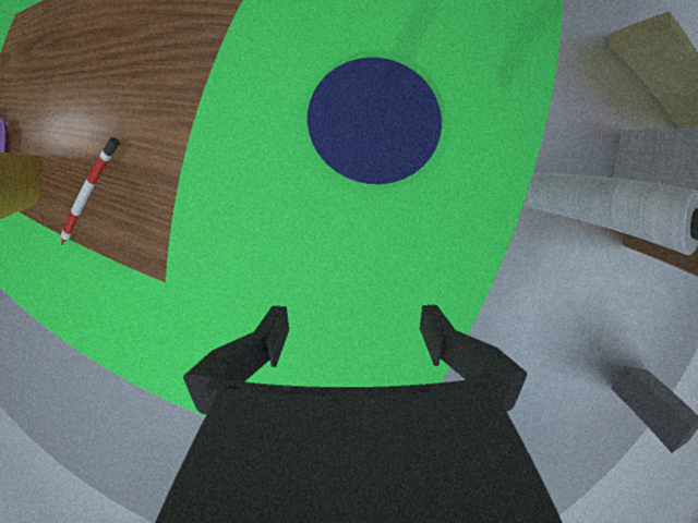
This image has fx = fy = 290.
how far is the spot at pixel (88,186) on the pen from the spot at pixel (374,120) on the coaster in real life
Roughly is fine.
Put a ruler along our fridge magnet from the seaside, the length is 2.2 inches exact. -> 10 inches.
